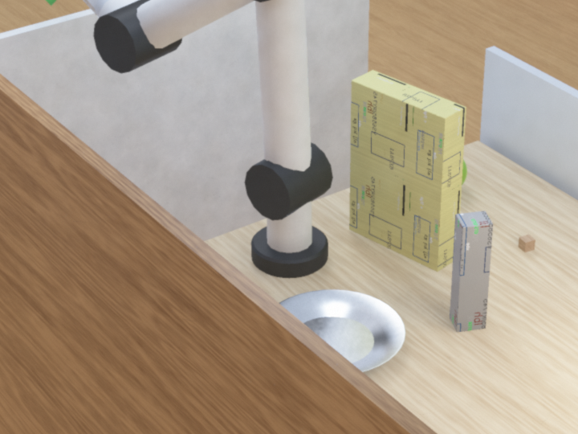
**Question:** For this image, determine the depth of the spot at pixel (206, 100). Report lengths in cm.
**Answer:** 298

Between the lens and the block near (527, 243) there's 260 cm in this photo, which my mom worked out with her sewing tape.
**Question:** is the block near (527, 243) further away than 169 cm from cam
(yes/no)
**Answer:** yes

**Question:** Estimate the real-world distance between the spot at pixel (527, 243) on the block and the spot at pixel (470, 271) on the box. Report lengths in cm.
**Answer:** 27

